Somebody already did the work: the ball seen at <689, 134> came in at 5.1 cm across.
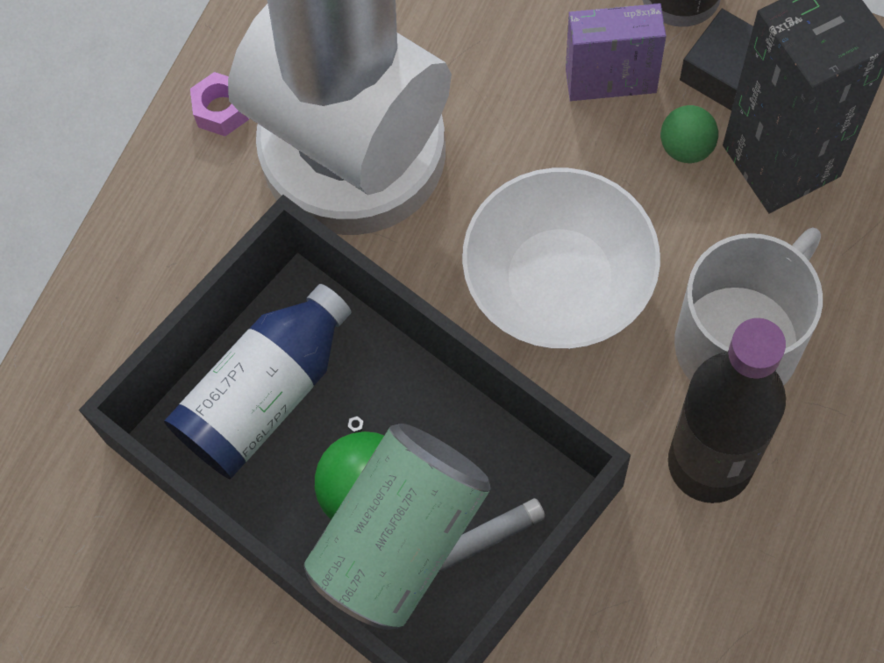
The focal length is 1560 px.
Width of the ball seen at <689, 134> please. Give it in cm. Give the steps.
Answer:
Physical size ≈ 5.1 cm (as stated)
So the width is 5.1 cm.
